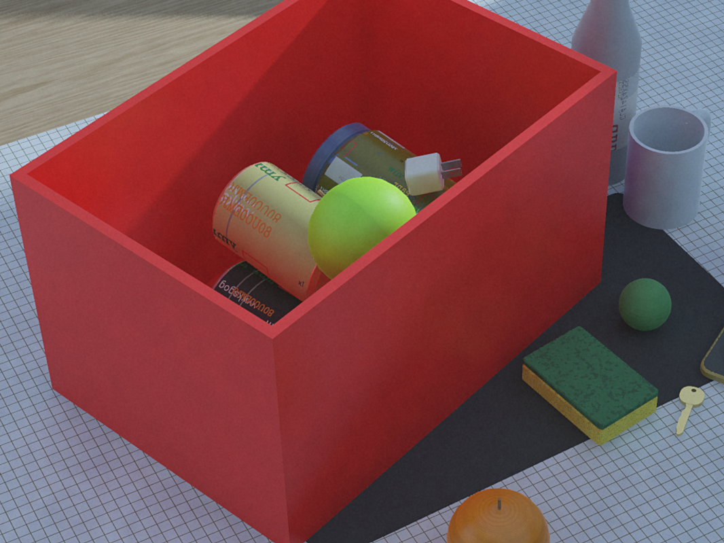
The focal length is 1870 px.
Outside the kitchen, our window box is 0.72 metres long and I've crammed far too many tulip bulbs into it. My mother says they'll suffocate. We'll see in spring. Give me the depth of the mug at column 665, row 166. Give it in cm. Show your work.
Physical size ≈ 10.7 cm
Edge pixels: (659, 228), (672, 105)
Size in the image = √((672 − 659)² + (228 − 105)²) = 124 px
Distance from the camera = focal length × physical size ÷ size in the image = 1870 × 10.7 ÷ 124 = 161.4 cm
